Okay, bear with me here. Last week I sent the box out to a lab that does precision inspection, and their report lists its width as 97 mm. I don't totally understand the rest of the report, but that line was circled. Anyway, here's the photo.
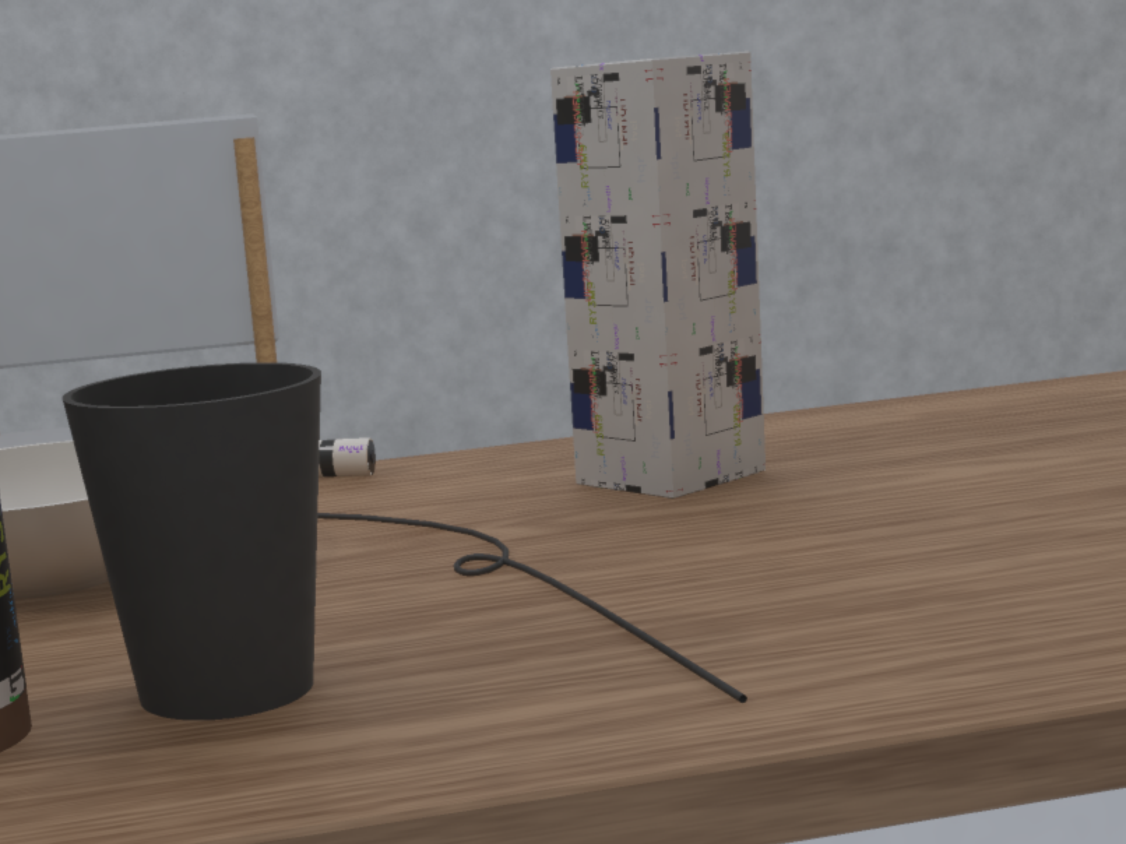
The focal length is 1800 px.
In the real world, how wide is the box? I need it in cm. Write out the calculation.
Actual size = 9.7 cm (given)
There's nothing to calculate: the width is 9.7 cm.
